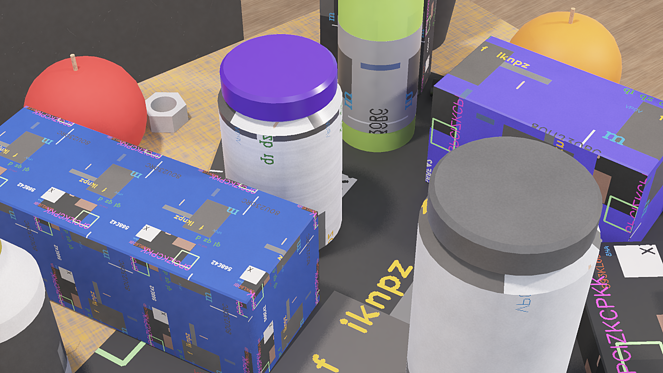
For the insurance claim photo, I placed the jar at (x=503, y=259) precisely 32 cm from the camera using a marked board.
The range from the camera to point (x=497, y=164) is 35 cm.
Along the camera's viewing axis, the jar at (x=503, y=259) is 32 cm out.
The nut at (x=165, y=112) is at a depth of 60 cm.
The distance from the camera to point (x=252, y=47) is 48 cm.
